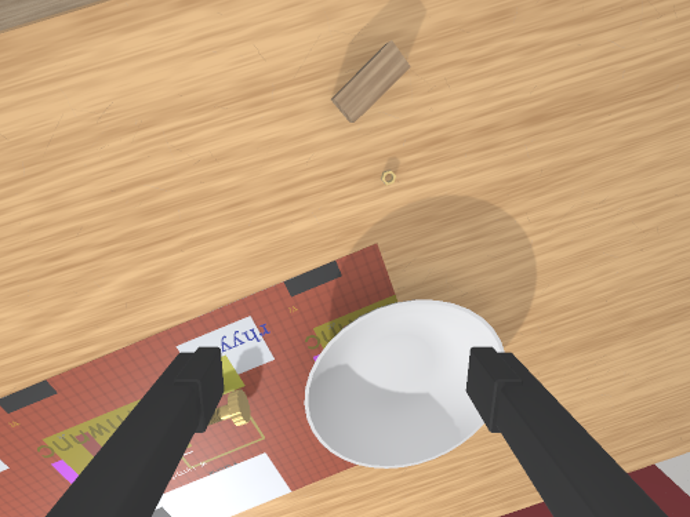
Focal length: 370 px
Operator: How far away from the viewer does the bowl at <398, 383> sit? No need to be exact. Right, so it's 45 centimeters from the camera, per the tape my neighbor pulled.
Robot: Based on your figure, 45 centimeters.
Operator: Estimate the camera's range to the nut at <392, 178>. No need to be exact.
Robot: The depth is 36 centimeters.
